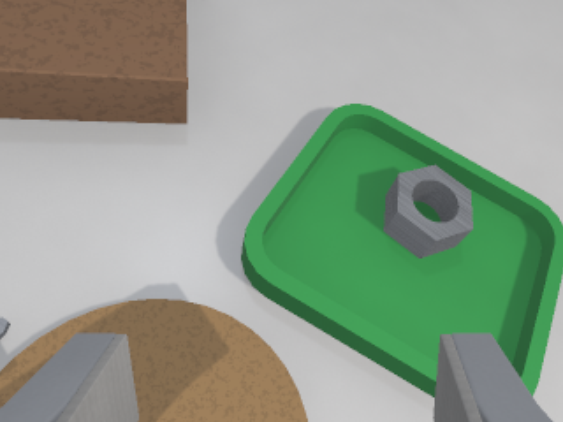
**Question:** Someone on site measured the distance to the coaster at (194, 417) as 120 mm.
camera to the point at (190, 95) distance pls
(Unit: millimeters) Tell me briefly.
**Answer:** It's 171 mm away.

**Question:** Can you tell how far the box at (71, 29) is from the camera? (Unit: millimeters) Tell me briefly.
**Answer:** 150 mm from the camera.

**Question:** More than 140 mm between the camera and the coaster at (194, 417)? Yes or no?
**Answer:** No

